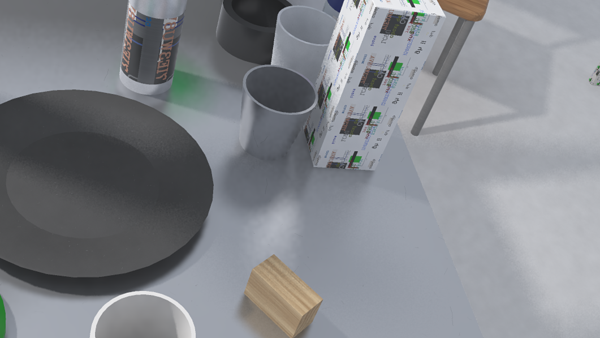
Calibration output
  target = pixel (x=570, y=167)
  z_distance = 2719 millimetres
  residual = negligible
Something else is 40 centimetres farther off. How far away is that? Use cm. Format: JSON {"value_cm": 311.9}
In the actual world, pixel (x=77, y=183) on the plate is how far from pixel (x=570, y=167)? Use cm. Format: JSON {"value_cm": 230}
